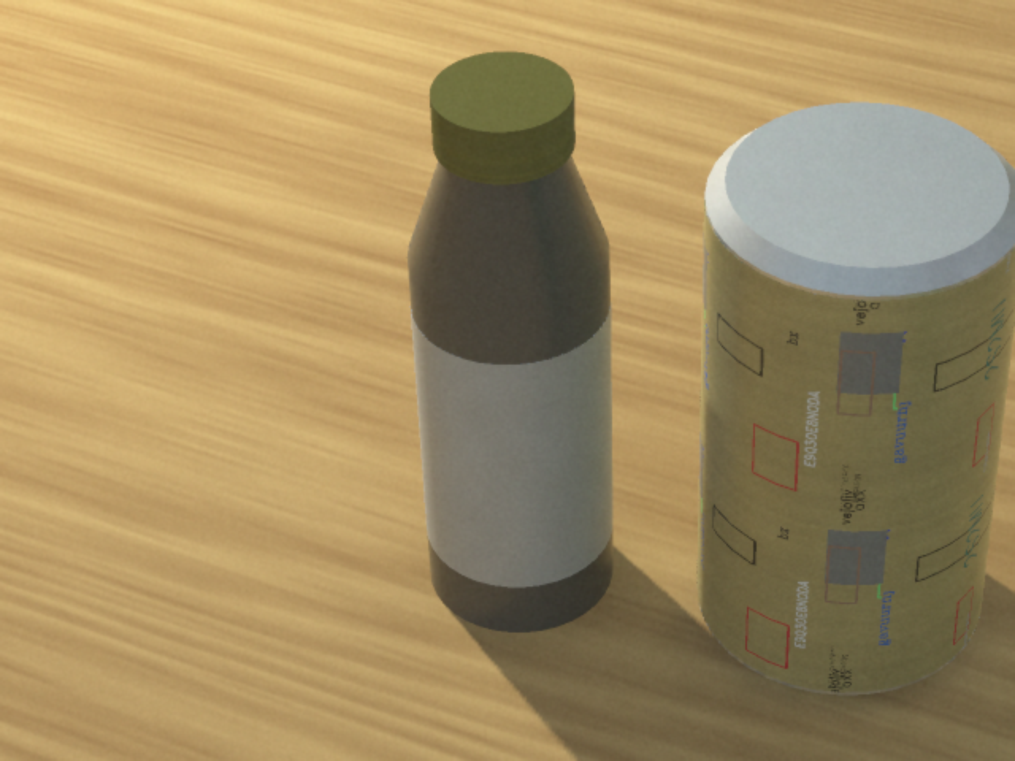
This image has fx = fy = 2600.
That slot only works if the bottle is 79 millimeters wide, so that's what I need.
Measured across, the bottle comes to 43 millimeters.
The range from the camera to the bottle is 554 millimeters.
